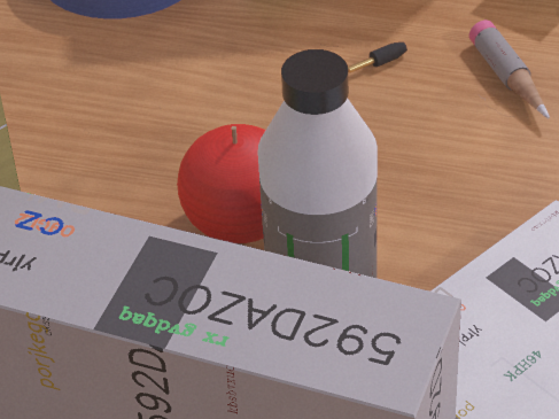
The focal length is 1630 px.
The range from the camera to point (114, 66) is 98 cm.
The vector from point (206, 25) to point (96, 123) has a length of 11 cm.
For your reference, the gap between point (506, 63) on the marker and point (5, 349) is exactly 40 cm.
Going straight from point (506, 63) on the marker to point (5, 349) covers 40 cm.
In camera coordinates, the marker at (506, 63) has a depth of 94 cm.
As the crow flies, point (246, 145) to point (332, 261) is 10 cm.
